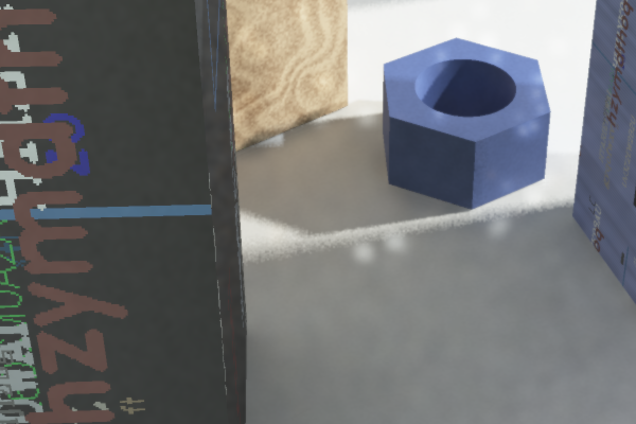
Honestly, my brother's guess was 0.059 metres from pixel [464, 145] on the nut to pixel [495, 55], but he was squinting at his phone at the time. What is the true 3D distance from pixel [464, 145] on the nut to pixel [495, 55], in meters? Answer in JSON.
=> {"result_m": 0.03}
